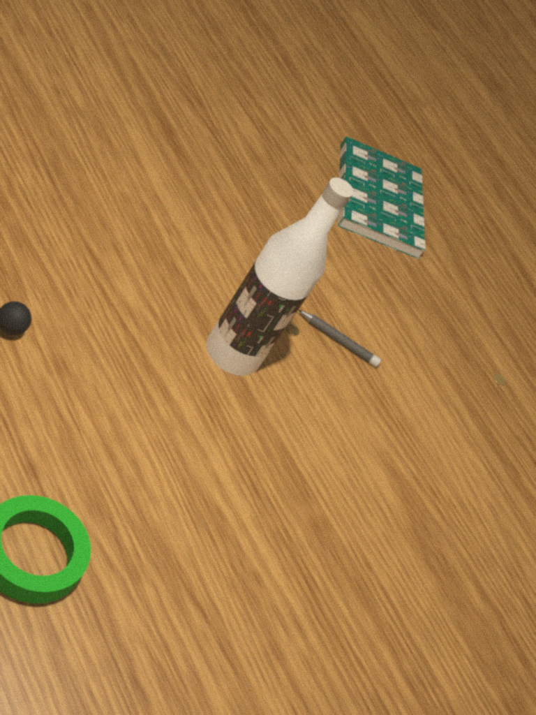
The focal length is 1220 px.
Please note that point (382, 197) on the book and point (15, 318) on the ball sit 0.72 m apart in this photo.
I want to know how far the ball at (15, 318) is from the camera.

1.4 m.

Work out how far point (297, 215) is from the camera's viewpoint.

1.82 m.

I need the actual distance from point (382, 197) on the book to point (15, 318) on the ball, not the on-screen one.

0.72 m.

